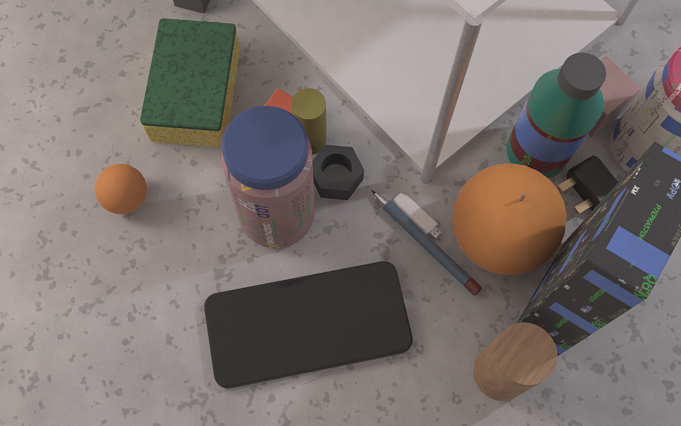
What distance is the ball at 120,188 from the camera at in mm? Around 582 mm.
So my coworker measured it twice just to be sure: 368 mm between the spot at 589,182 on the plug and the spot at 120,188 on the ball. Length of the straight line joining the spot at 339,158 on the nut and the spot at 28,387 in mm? I get 294 mm.
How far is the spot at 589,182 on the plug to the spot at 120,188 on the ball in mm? 368 mm, as you mentioned.
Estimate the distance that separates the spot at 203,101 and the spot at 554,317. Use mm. It comes to 315 mm.
